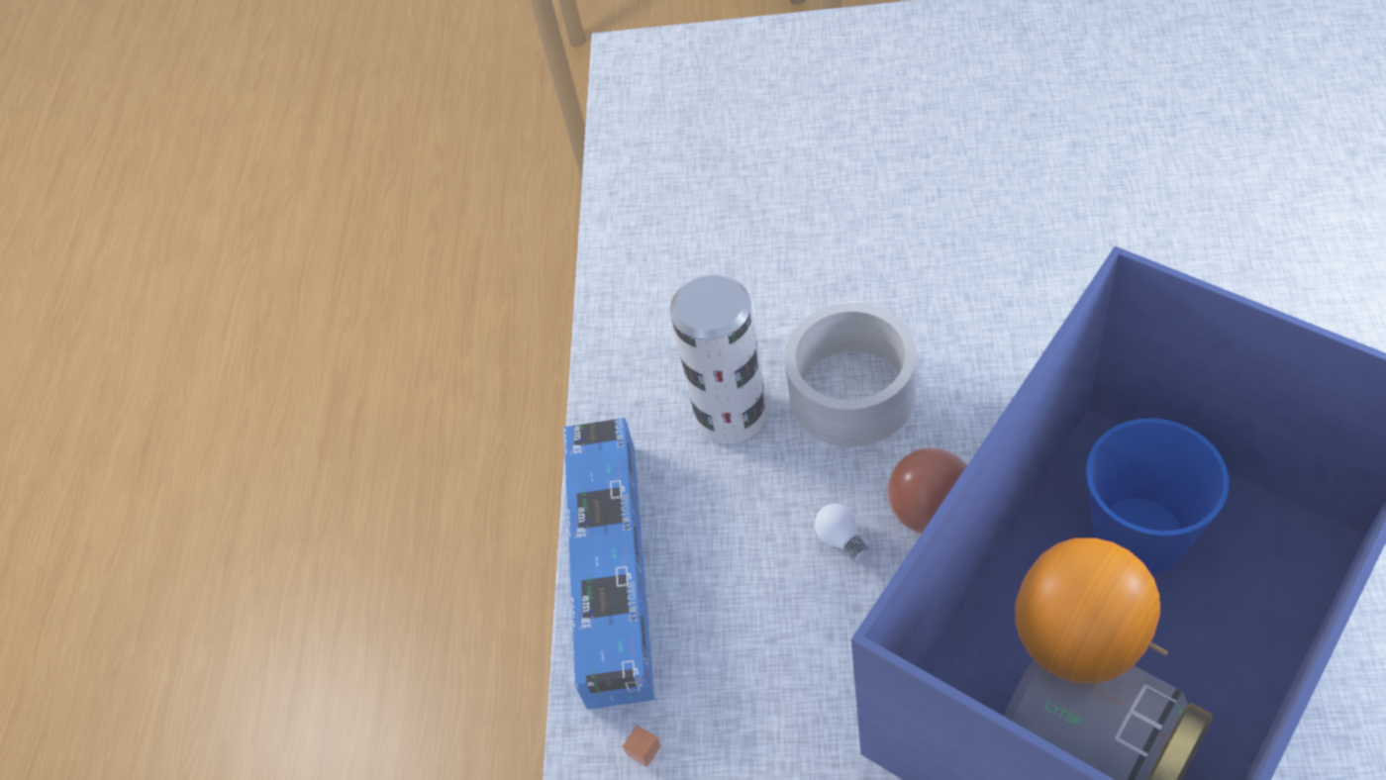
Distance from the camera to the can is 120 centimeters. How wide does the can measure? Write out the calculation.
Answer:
Distance ≈ 120.0 cm, as given
Edges: (683, 367), (757, 350)
Apparent size = sqrt((757 - 683)^2 + (367 - 350)^2) = 76 px
Focal length ≈ 1350 px
True size = distance * apparent size / focal length = 120.0 * 76 / 1350 = 6.8 cm
